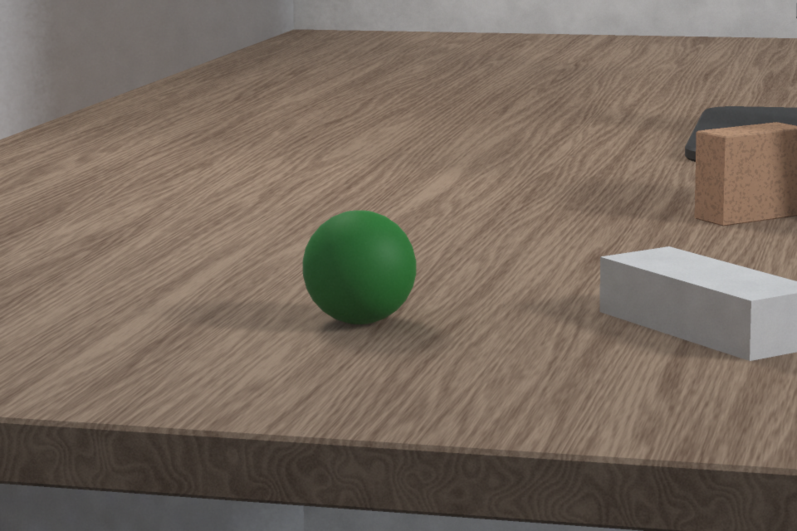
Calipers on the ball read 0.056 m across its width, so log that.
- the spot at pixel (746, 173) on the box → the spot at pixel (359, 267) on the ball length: 0.359 m.
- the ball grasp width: 0.056 m.
